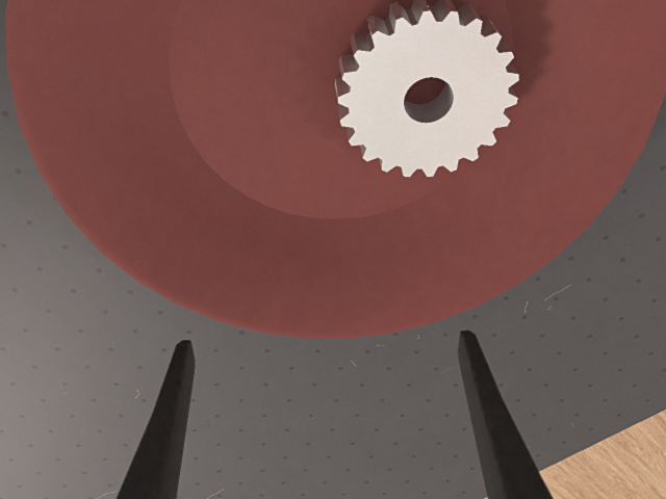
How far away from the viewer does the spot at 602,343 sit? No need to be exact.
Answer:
It's roughly 12 inches from the lens.
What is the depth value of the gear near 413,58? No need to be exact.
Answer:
About 8 inches from the camera.
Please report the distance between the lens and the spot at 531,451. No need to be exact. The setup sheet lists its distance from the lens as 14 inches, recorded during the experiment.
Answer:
The camera is 14 inches from the spot at 531,451.
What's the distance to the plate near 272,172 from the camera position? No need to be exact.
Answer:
Depth: 9 inches.
